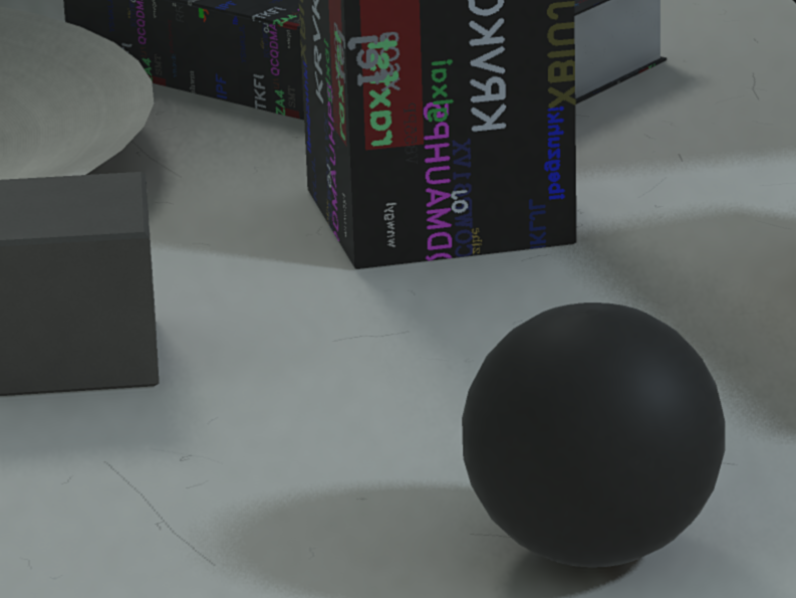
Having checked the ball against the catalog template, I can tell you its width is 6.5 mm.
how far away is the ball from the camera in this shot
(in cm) 79.6 cm
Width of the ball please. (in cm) 6.5 mm can't be right. It looks like about 6.5 cm.
